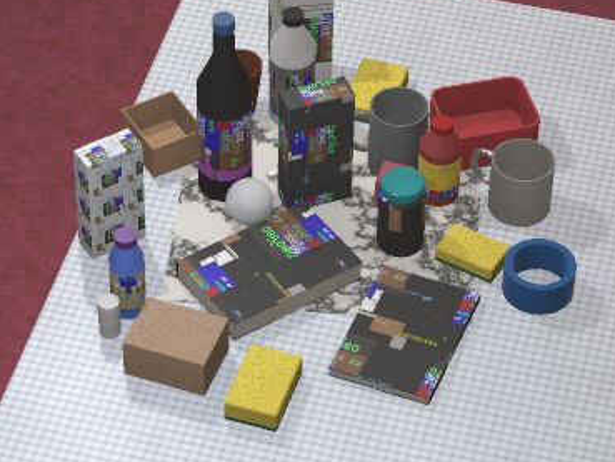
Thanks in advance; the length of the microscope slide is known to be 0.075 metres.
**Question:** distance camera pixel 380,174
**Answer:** about 3.75 metres

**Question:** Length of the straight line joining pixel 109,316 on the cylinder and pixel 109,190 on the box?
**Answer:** about 0.18 metres

